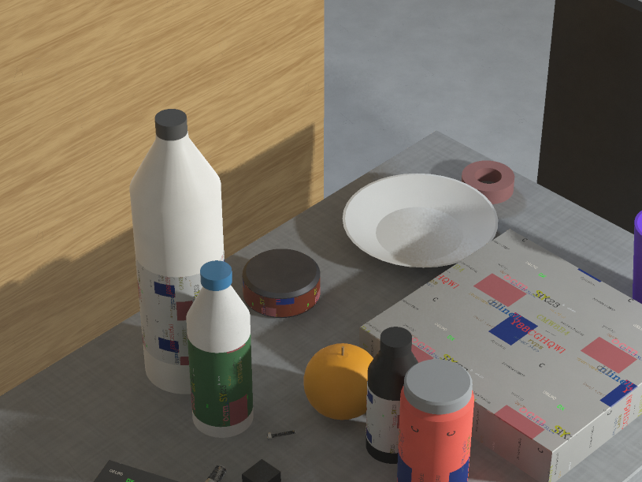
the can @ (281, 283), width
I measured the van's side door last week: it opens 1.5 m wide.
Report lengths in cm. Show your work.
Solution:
Distance ≈ 185.6 cm
Edge pixels: (243, 283), (320, 283)
Apparent size = 320 - 243 = 77 px
Focal length ≈ 1720 px
True size = distance · apparent size / focal length = 185.6 · 77 / 1720 = 8.3 cm
